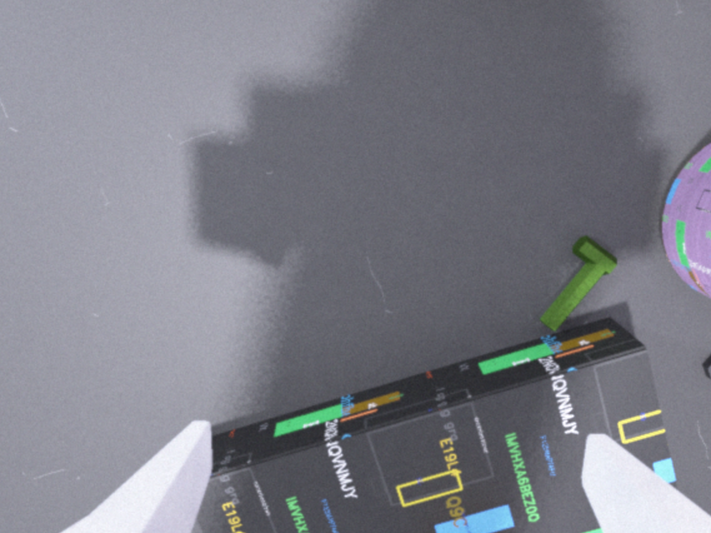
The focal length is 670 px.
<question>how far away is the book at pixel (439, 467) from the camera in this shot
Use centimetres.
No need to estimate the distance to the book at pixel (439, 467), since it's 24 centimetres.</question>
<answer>According to the information above, 24 centimetres.</answer>
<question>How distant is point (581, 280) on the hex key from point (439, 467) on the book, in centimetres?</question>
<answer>Straight line: 8.7 centimetres.</answer>
